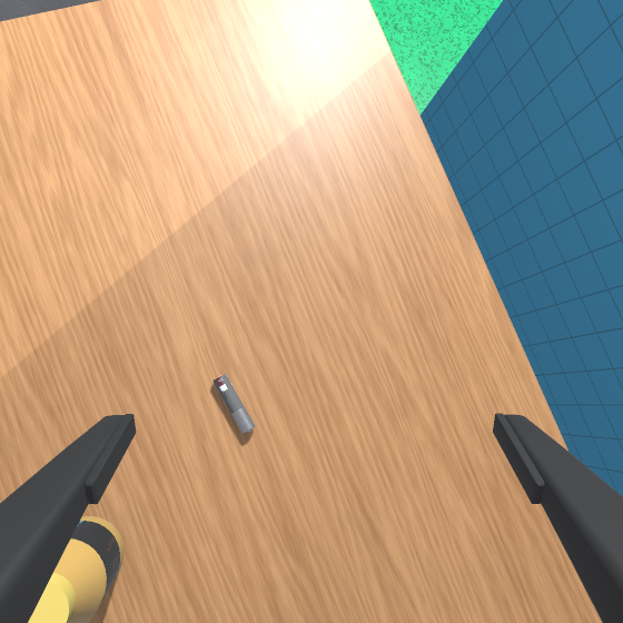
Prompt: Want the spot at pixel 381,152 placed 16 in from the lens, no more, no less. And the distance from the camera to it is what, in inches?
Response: 17.5 in

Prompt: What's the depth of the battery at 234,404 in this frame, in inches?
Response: 14.9 in

